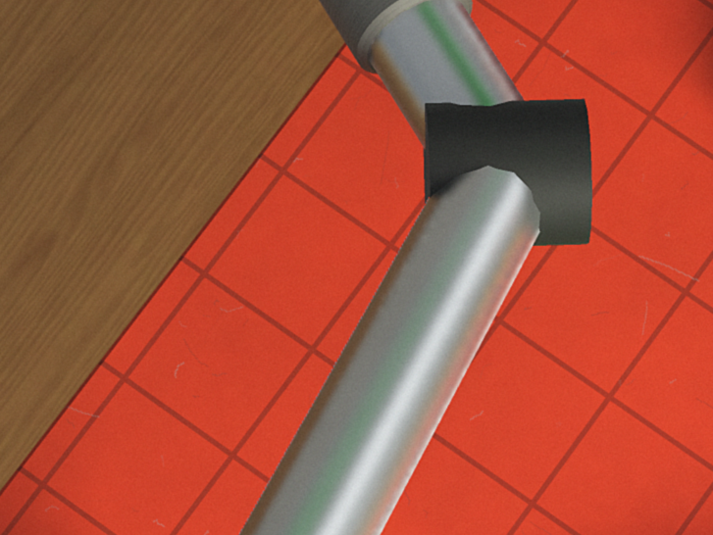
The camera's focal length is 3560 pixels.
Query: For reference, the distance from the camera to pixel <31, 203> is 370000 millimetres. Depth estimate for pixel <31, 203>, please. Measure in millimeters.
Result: I think there's been a mix-up: it looks like 2400 millimetres, not 370000 millimetres.
